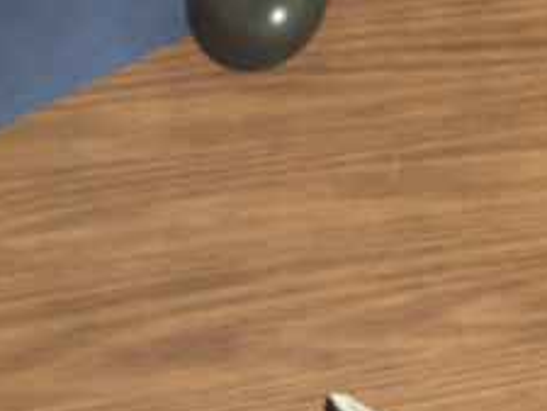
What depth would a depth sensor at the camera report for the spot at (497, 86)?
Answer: 37.3 cm.
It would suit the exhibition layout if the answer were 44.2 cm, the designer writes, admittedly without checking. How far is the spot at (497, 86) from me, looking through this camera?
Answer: 37.3 cm.
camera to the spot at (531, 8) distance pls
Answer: 39.4 cm.
